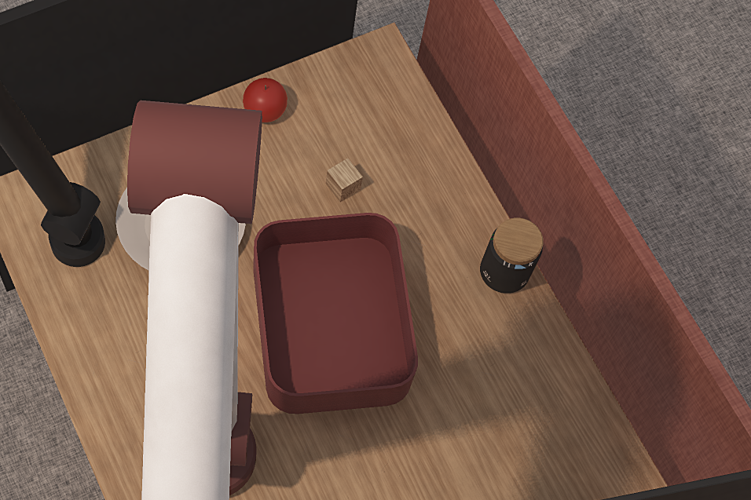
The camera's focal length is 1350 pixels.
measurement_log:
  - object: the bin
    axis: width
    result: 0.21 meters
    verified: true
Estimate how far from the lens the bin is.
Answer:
The camera is 1.89 meters from the bin.
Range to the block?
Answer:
1.93 meters.
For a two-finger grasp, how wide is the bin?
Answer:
0.21 meters wide.
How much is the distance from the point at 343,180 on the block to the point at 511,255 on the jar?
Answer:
I get 0.27 meters.
